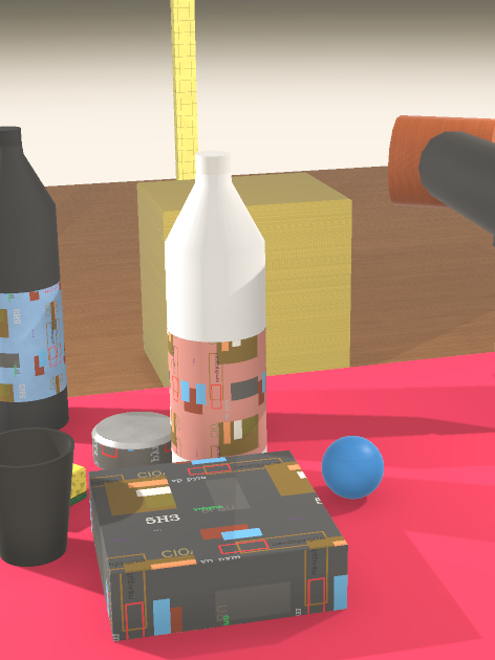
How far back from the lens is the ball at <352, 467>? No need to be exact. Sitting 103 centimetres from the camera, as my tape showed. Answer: 103 centimetres.
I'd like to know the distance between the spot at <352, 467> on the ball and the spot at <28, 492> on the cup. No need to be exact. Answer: 29 centimetres.
